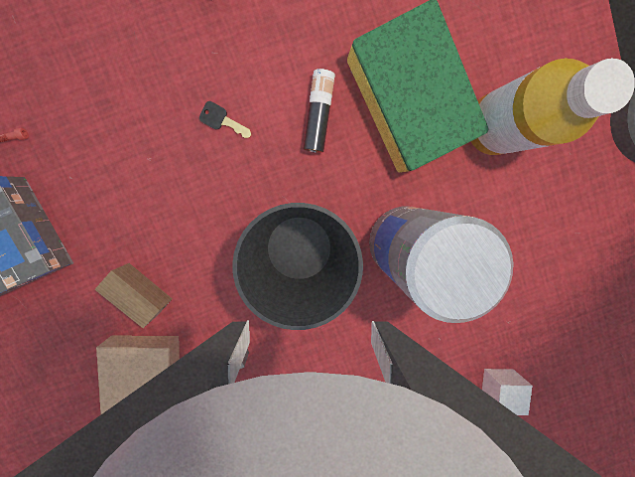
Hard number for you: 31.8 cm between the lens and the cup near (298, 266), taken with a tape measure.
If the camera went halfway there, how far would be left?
That would be 15.9 cm.
